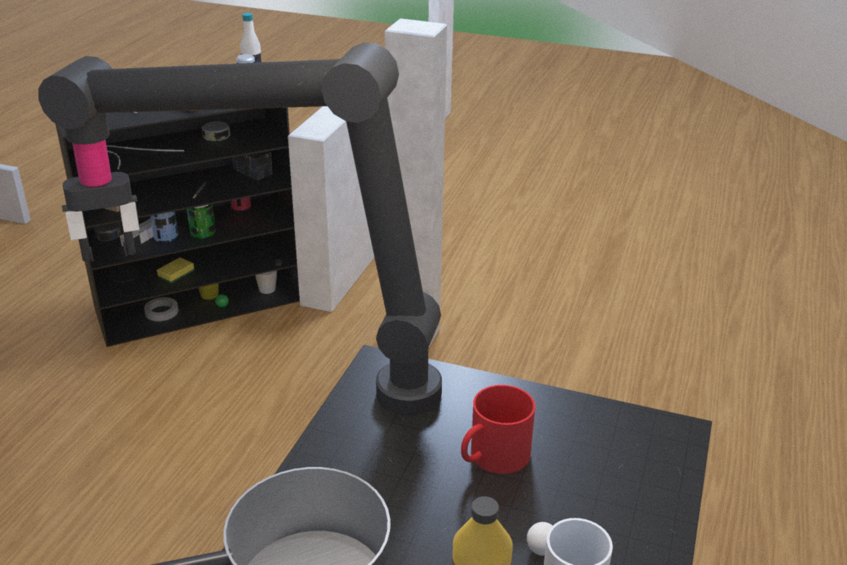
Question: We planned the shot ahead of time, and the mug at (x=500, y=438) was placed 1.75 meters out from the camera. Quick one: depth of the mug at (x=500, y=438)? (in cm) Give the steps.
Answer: Depth ≈ 175.0 cm (from the question)
Answer: 175.0 cm
